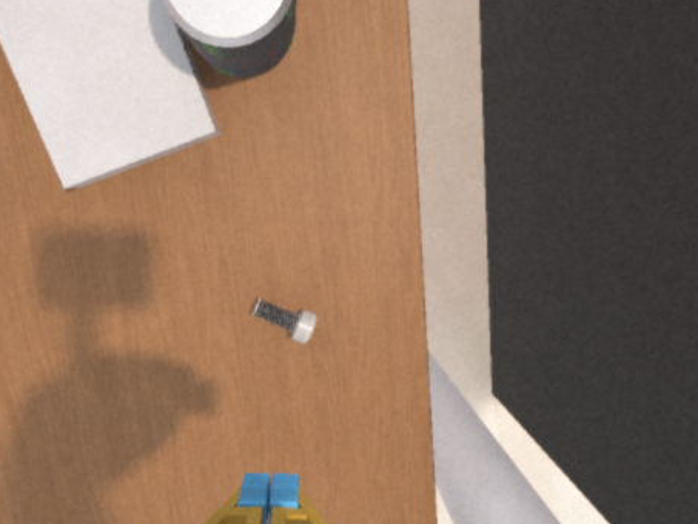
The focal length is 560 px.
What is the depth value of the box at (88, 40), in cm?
35.9 centimeters
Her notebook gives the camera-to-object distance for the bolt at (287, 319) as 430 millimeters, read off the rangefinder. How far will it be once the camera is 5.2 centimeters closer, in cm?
37.8 centimeters
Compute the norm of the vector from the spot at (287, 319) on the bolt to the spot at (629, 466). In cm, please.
55.1 centimeters
